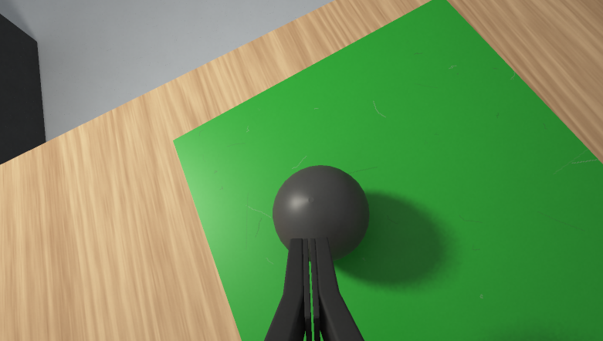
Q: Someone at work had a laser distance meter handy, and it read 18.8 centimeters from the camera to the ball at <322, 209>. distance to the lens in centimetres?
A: 18.8
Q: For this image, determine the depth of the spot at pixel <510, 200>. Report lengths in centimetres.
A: 22.2
